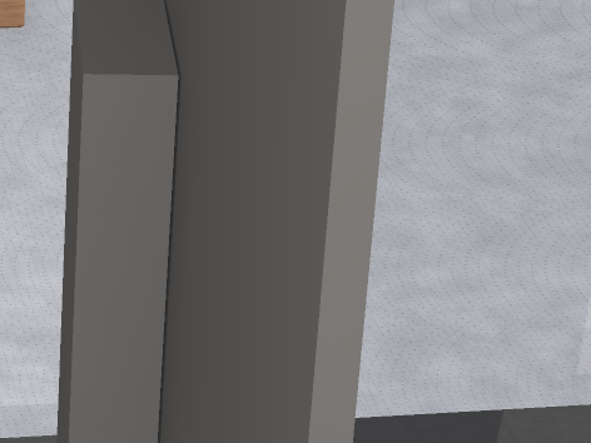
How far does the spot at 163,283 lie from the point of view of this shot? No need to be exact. 75 cm
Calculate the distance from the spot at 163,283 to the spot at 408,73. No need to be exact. 285 cm
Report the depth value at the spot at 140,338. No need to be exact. 76 cm
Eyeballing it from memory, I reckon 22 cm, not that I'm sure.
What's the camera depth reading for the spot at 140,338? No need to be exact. 76 cm
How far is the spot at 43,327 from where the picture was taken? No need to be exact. 292 cm
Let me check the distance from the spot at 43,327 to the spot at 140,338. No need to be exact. 217 cm
